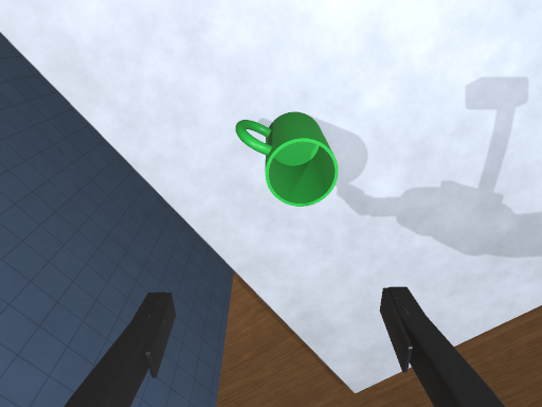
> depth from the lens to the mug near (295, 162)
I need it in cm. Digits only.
43
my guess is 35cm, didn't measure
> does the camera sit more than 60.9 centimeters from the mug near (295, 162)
No
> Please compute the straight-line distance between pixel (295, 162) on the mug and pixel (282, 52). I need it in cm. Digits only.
12.2
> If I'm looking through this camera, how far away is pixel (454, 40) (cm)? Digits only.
37.7
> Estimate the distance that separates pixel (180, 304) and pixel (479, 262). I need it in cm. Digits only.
69.6
